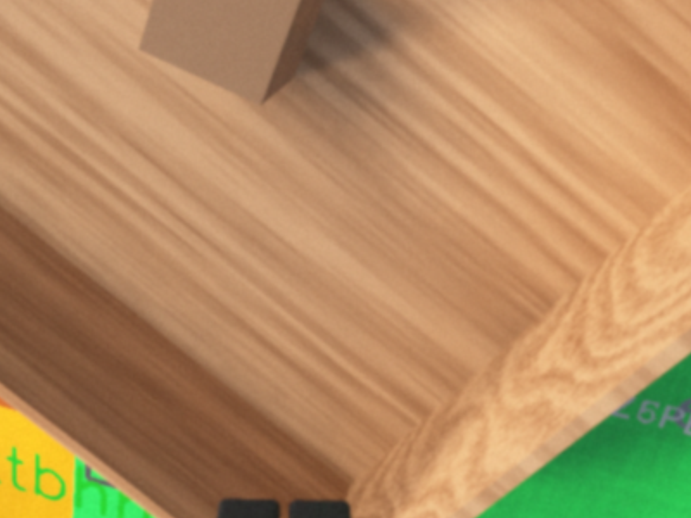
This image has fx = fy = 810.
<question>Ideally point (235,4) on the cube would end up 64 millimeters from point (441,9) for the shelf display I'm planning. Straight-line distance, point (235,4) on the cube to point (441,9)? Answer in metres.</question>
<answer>0.049 metres</answer>
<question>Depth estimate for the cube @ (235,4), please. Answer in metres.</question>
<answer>0.162 metres</answer>
